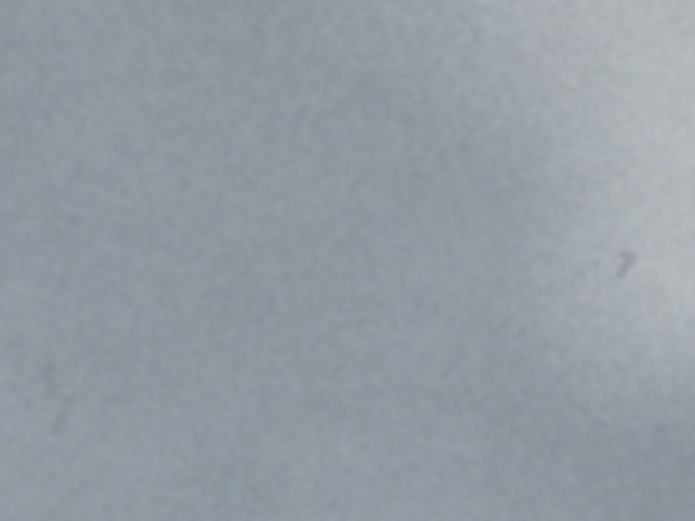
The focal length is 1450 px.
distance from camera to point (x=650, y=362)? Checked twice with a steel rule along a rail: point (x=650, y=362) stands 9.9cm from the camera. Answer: 9.9cm
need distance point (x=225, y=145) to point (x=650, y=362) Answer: 3.2cm
